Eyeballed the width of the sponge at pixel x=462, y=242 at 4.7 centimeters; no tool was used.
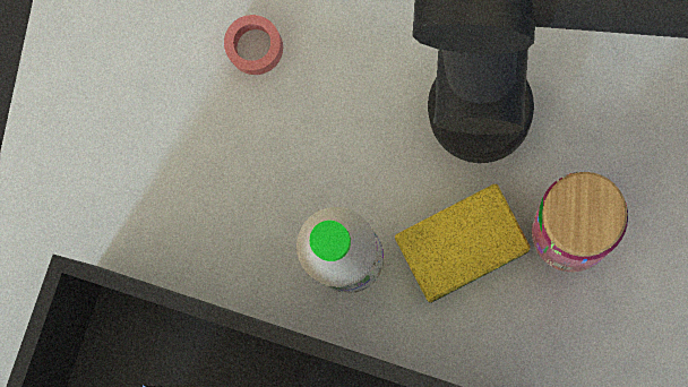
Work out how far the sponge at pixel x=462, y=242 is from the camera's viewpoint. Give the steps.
Real size: about 6.4 cm
Endpoints: (445, 209), (480, 277)
Apparent size = sqrt((480 - 445)^2 + (277 - 209)^2) = 76 px
Focal length: about 1350 px
Distance from the camera = focal length * real size / apparent size = 1350 * 6.4 / 76 = 113.7 cm
